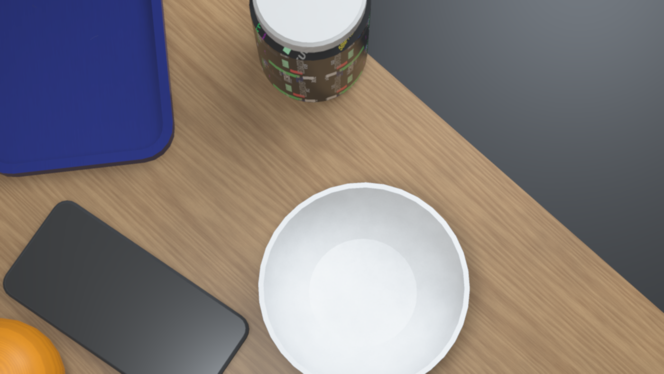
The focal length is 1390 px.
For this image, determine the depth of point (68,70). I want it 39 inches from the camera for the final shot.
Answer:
35 inches.
